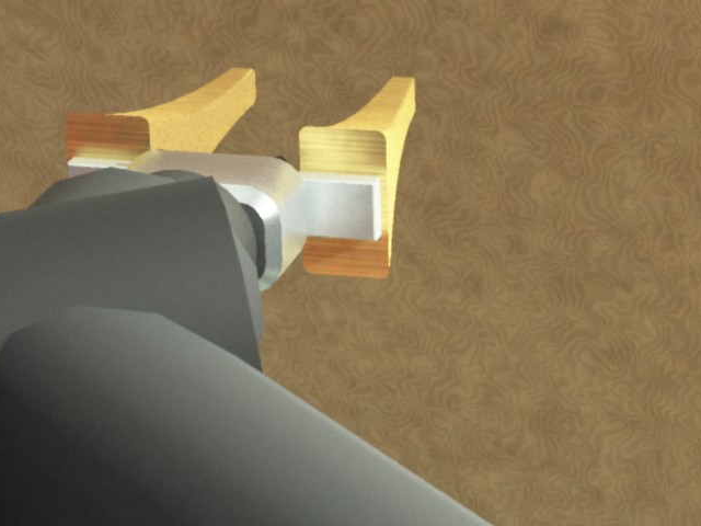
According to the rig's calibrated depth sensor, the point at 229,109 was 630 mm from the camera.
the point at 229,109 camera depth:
630 mm
